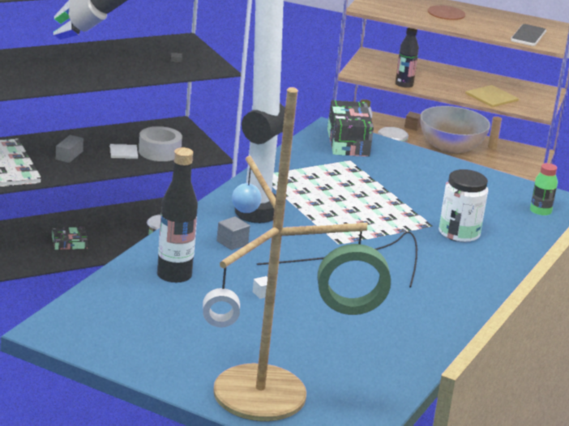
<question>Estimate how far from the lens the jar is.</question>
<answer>2.79 m</answer>
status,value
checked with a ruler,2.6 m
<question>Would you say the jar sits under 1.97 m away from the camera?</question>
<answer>No</answer>
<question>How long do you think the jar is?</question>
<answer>0.12 m</answer>
